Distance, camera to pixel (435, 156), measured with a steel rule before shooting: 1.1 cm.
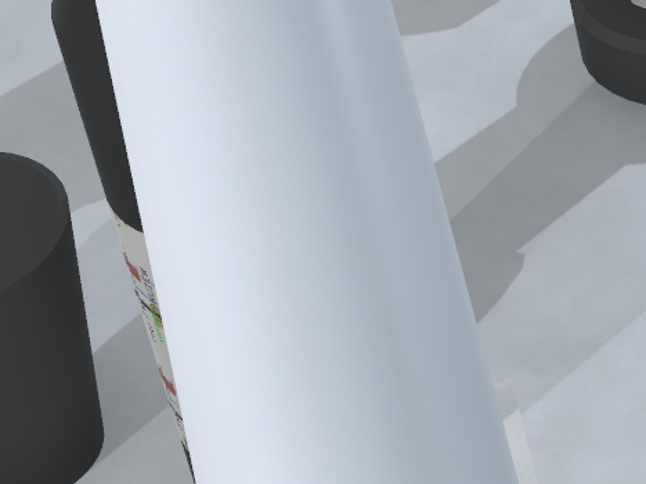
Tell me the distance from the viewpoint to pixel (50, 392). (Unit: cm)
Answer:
163 cm
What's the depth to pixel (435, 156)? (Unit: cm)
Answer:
Roughly 177 cm. The 1.1 cm figure must have the wrong number or unit.
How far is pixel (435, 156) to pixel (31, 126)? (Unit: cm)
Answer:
18 cm
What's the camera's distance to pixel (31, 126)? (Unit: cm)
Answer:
184 cm
